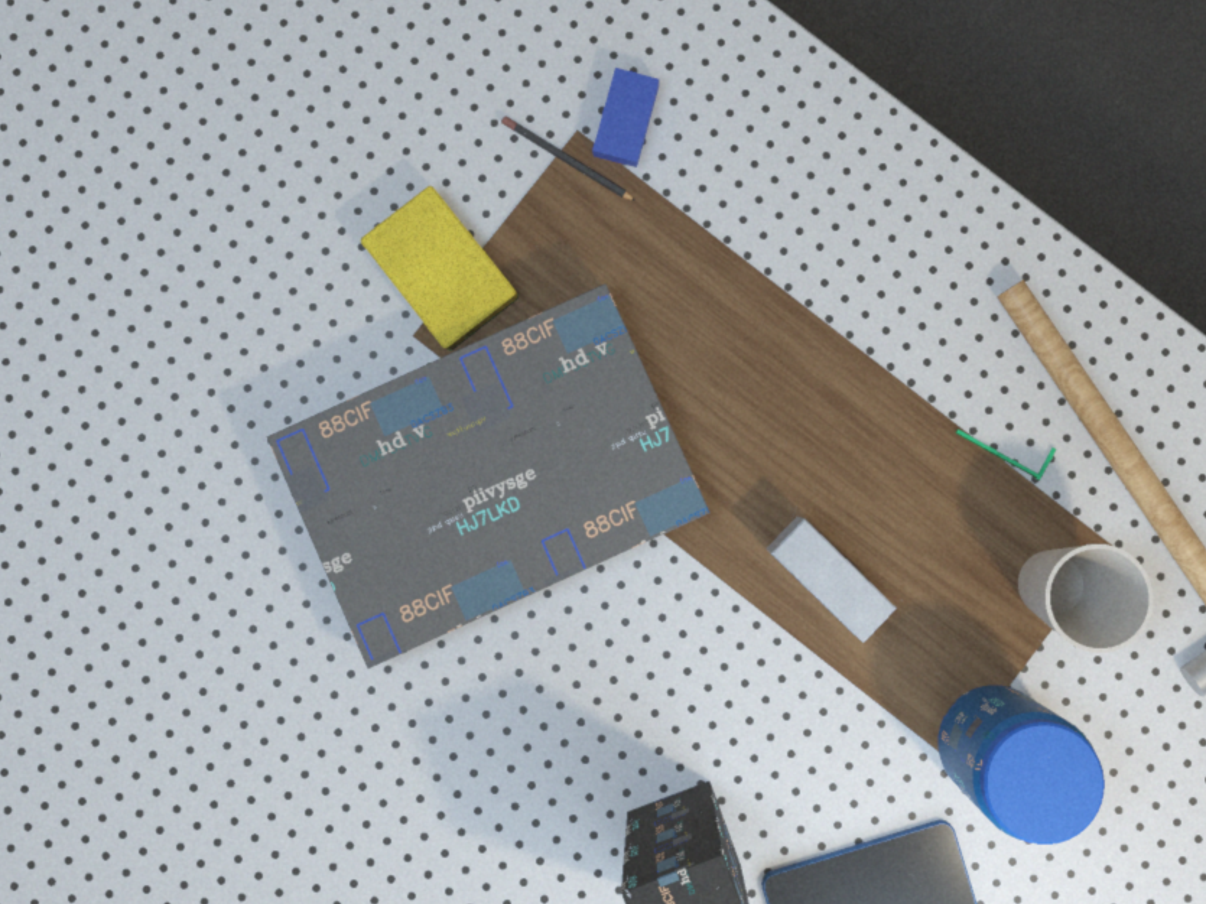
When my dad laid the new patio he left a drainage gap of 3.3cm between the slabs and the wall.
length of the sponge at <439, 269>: 11cm.
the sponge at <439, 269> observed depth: 106cm.
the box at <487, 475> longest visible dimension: 28cm.
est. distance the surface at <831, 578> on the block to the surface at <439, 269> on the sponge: 38cm.
